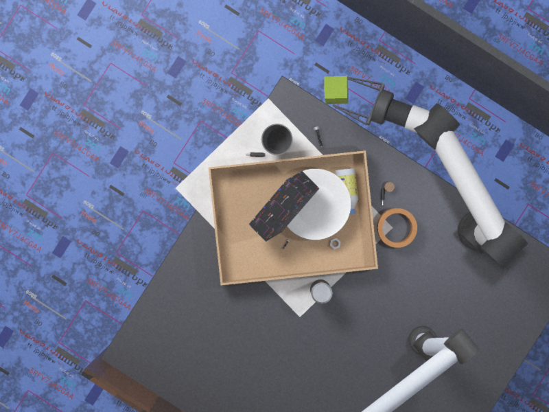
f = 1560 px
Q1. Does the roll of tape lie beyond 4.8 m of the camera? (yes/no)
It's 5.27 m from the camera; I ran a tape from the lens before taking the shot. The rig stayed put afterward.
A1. yes

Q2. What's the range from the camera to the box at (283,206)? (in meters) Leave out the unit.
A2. 5.1

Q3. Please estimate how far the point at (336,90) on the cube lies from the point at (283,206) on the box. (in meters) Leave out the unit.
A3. 0.42

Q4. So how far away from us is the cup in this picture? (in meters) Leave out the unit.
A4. 5.32

